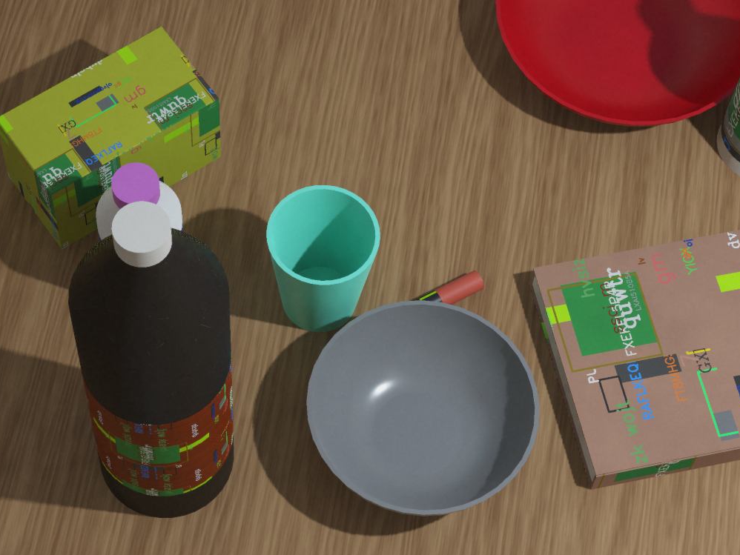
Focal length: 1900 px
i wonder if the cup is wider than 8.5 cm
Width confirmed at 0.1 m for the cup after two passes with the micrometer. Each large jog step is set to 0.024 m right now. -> yes
